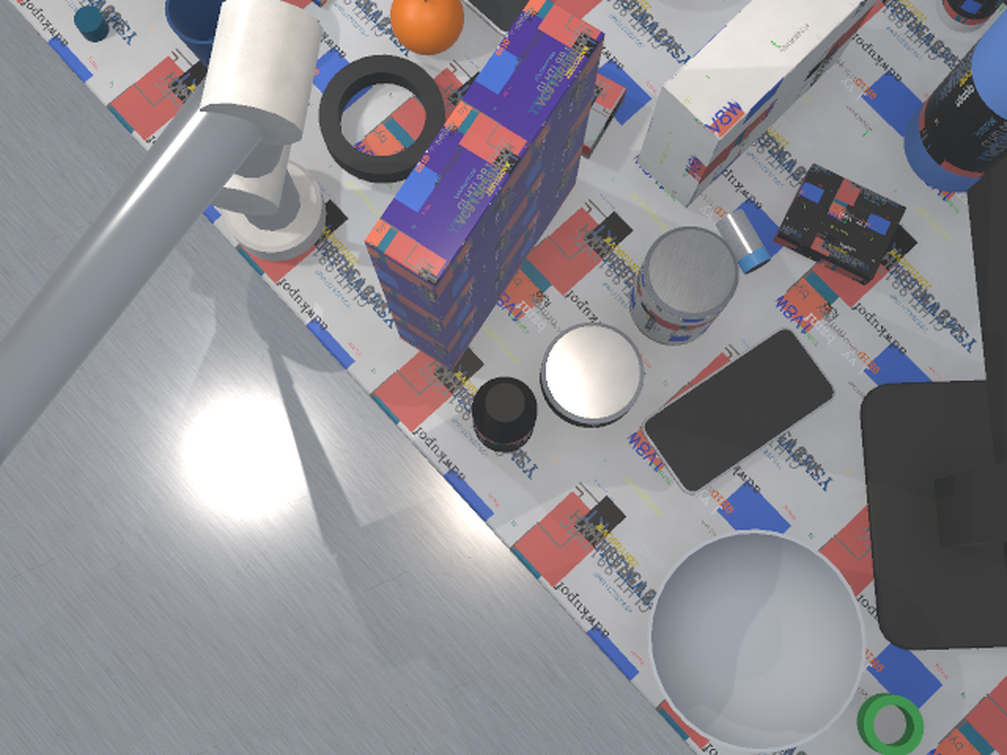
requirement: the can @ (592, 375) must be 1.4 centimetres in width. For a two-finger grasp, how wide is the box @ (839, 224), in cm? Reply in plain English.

Maybe 8.7 centimetres.

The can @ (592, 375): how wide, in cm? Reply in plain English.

I'd say 8.4 centimetres.

